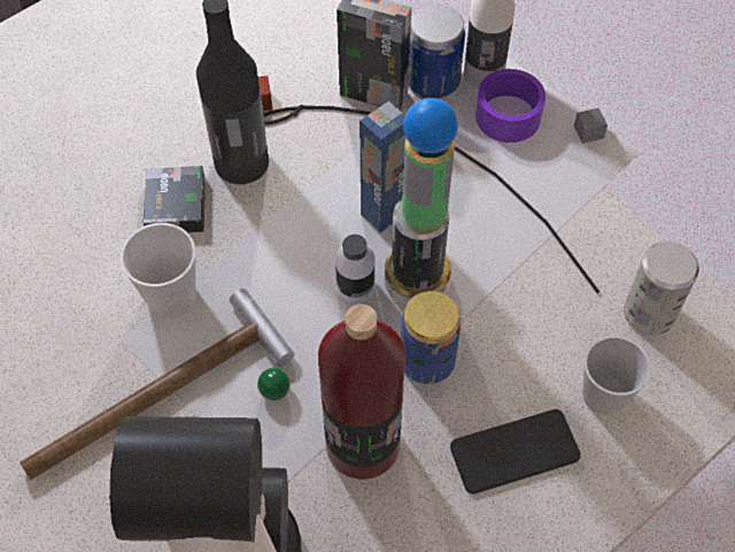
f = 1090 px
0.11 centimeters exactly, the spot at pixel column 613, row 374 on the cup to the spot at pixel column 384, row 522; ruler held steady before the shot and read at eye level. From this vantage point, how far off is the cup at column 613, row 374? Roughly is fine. 133 centimeters
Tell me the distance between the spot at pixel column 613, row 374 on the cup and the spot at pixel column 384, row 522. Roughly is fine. That 0.11 centimeters doesn't fit this picture. I'd estimate 33 centimeters.
